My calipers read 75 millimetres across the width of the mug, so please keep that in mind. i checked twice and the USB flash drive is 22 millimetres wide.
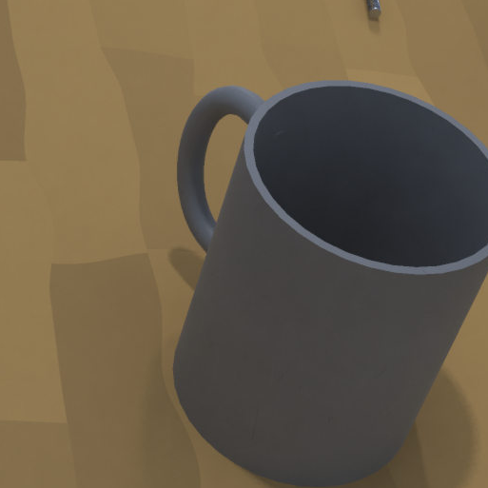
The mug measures 75 millimetres across.
